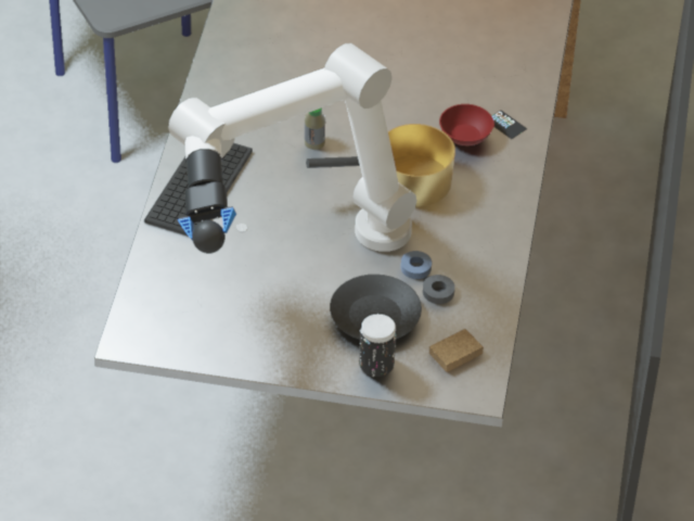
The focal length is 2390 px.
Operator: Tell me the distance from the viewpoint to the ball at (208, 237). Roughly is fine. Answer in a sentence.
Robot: Seen from the camera, the ball at (208, 237) lies at a depth of 4.7 metres.
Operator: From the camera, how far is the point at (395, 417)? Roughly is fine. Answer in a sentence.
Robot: The point at (395, 417) has a depth from the camera of 5.7 metres.
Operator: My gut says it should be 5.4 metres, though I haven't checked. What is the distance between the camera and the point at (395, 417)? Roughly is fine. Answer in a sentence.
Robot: The distance between the lens and the point at (395, 417) is 5.7 metres.
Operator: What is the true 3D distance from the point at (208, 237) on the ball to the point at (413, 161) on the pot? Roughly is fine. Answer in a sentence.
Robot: The point at (208, 237) on the ball and the point at (413, 161) on the pot are 0.8 metres apart.
